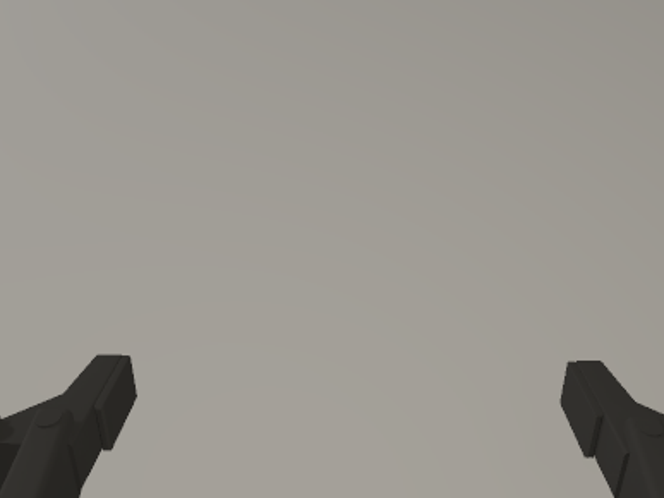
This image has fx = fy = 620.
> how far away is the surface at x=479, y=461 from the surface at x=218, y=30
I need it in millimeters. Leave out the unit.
206
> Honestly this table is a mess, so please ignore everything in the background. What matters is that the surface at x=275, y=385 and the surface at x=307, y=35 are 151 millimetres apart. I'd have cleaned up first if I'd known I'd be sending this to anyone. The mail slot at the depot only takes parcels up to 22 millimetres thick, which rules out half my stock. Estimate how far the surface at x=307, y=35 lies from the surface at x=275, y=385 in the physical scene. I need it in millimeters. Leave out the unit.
151
